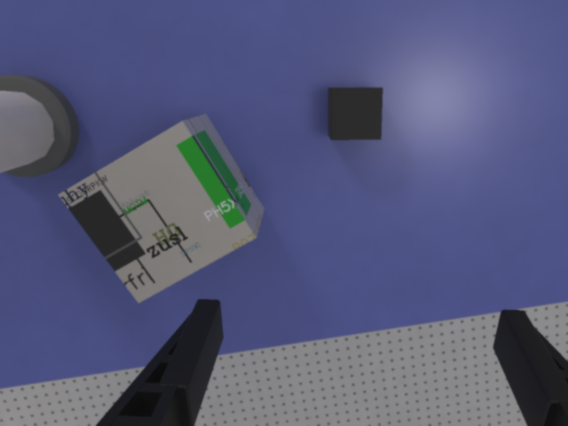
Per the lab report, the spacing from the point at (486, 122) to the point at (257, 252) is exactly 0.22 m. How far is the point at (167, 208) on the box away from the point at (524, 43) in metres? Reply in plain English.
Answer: 0.298 m
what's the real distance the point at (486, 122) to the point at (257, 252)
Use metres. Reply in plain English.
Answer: According to the information above, 0.22 m.
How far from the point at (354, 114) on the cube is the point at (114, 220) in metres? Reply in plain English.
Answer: It comes to 0.182 m.
